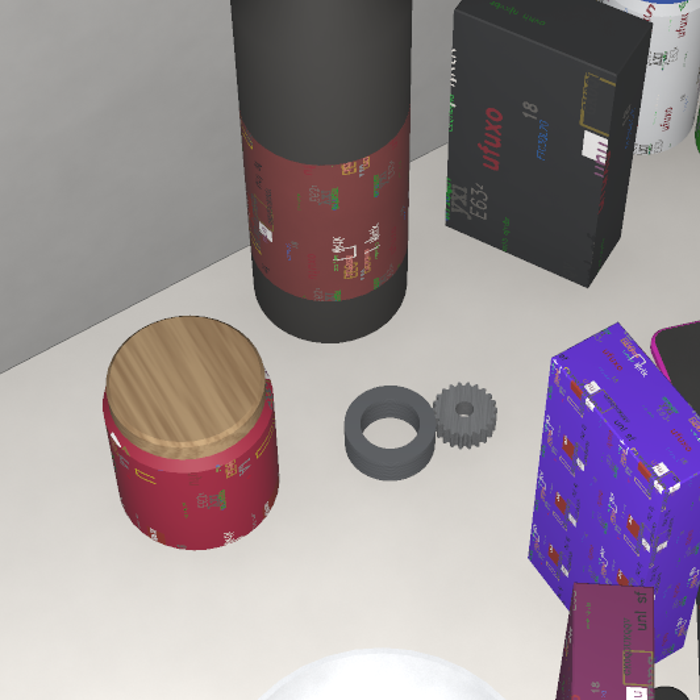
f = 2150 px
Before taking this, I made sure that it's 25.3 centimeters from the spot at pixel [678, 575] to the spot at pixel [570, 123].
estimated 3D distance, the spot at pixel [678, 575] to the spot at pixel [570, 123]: 25.3 centimeters
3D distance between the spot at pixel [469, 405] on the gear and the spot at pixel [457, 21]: 20.7 centimeters
